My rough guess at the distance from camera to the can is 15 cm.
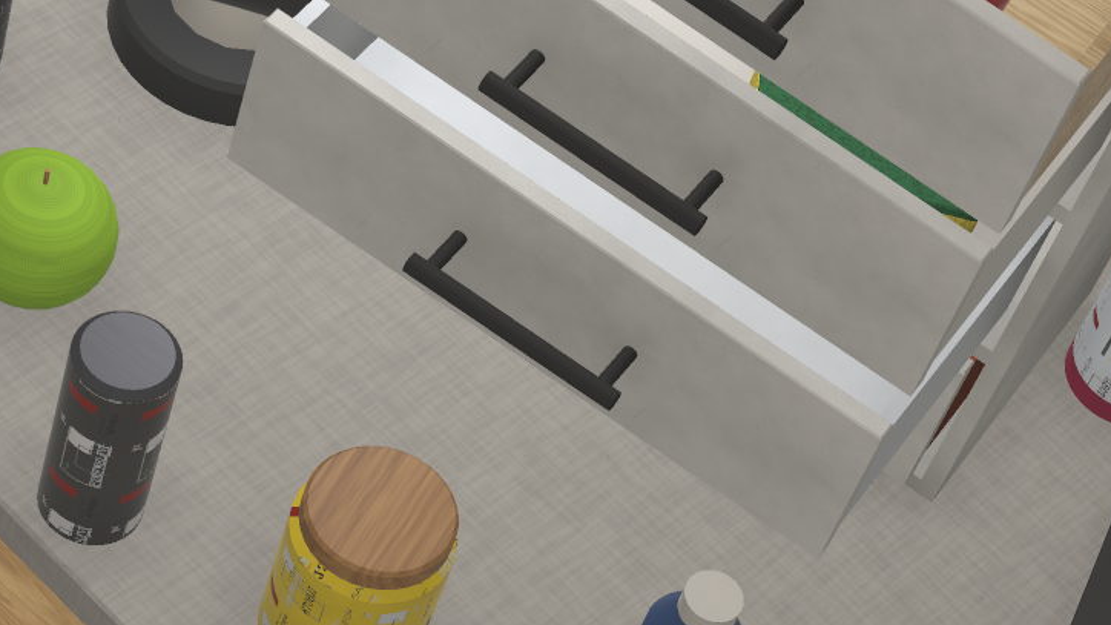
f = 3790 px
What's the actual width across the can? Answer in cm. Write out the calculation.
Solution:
Depth ≈ 182.1 cm
Endpoints: (55, 413), (162, 442)
Size in pixels = √((162 − 55)² + (442 − 413)²) = 111 px
Real size = depth × size in pixels / focal length = 182.1 × 111 / 3790 = 5.3 cm
